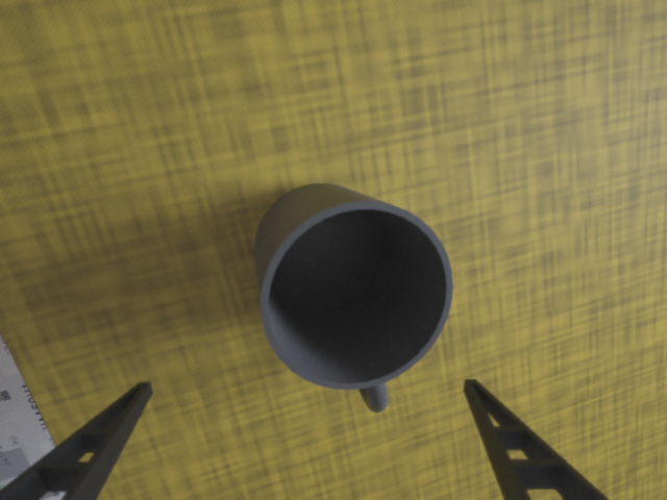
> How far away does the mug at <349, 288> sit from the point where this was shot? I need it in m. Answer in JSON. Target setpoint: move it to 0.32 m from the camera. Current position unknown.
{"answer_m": 0.248}
